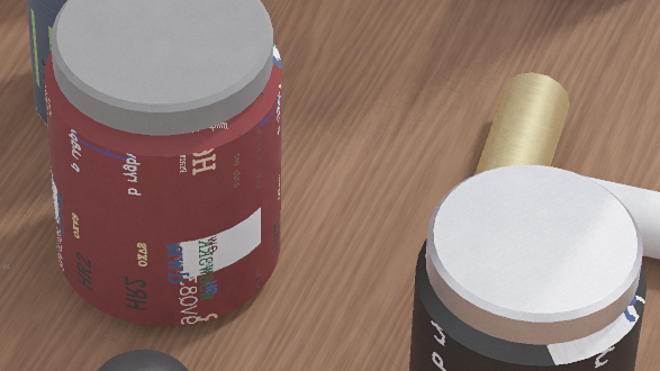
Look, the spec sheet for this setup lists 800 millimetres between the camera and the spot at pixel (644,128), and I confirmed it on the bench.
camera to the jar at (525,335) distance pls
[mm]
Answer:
647 millimetres
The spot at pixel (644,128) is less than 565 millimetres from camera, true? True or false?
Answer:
false
